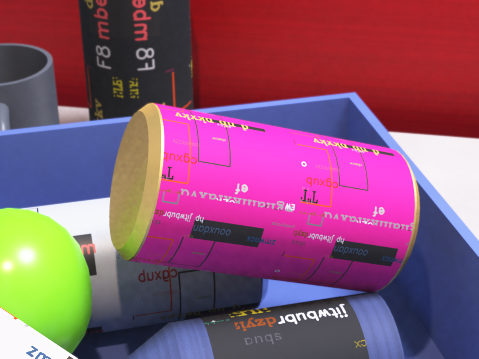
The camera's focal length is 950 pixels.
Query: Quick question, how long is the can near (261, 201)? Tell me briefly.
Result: 5.2 inches, roughly.
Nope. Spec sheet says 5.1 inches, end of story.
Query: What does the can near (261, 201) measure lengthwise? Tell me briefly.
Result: From what you told me, 5.1 inches.
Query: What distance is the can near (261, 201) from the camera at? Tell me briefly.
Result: 14.6 inches from the camera.
